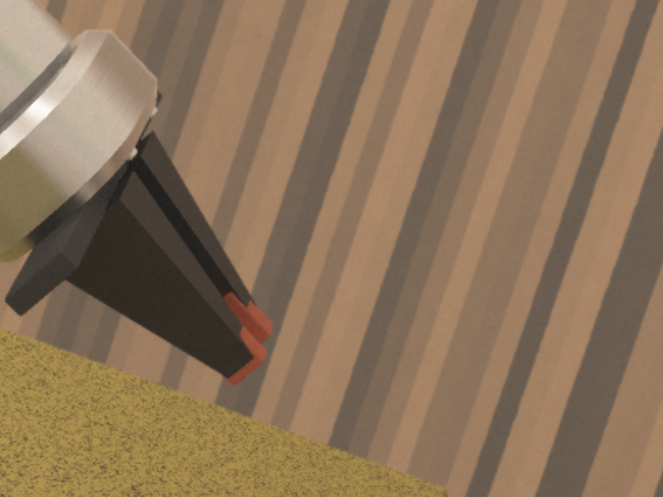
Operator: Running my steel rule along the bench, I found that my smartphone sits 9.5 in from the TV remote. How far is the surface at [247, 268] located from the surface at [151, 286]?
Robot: About 104.3 in.
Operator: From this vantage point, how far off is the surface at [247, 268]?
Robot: Its depth is about 125.9 in.
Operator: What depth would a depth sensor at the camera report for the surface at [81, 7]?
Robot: It's 129.3 in away.
